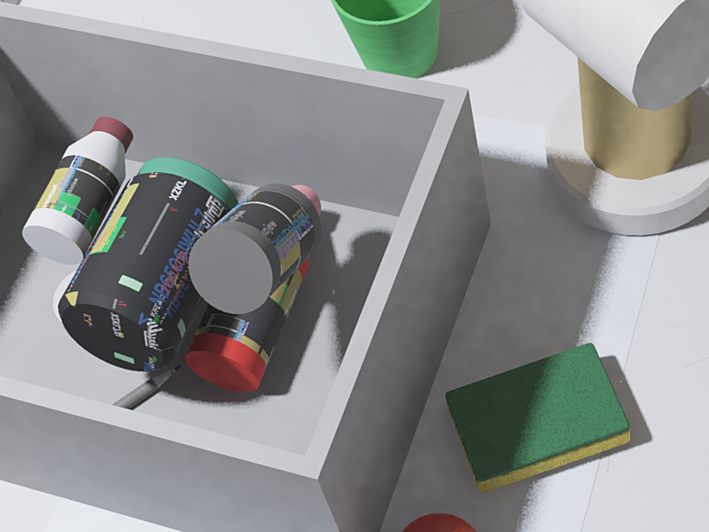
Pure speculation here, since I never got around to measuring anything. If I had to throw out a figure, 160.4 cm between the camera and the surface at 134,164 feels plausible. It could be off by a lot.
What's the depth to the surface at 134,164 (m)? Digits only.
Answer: 1.372
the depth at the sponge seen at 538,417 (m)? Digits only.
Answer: 1.173
